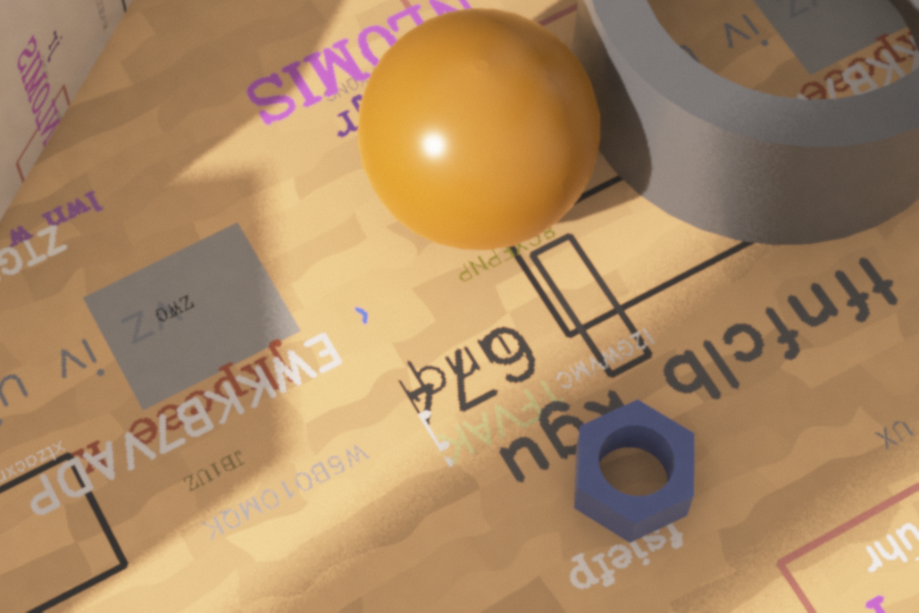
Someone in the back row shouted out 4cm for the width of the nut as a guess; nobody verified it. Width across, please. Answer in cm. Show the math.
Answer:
Depth ≈ 46.1 cm
Edges: (575, 470), (693, 472)
Size in the image = √((693 - 575)² + (472 - 470)²) = 118 px
Focal length ≈ 2070 px
Actual size = depth · size in the image / focal length = 46.1 · 118 / 2070 = 2.6 cm
